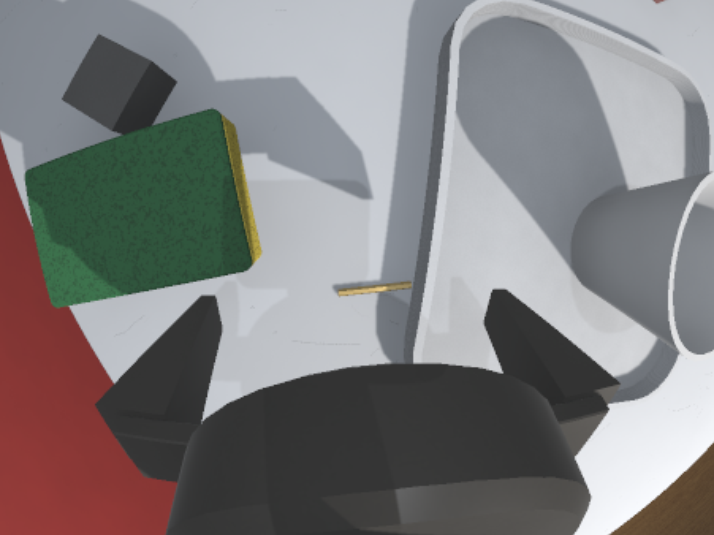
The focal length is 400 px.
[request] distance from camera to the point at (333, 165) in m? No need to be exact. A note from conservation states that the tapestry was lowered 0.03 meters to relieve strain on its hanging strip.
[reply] 0.18 meters
